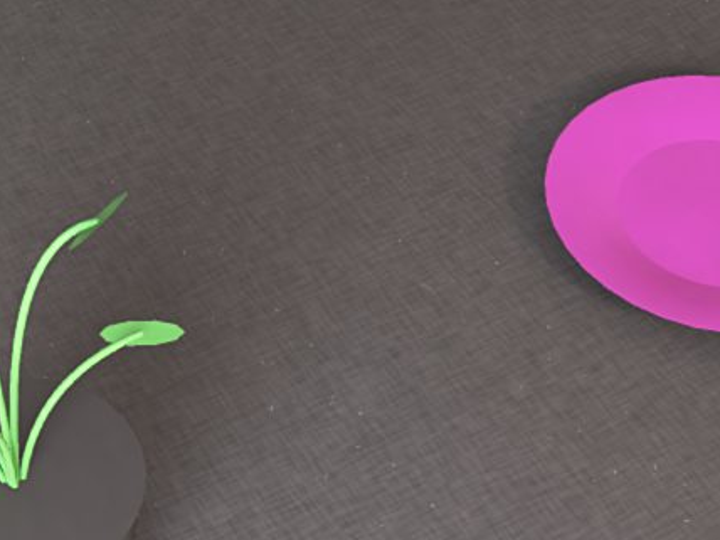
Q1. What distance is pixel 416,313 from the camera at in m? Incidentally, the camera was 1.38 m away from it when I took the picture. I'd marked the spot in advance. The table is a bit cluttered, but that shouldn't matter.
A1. 1.38 m

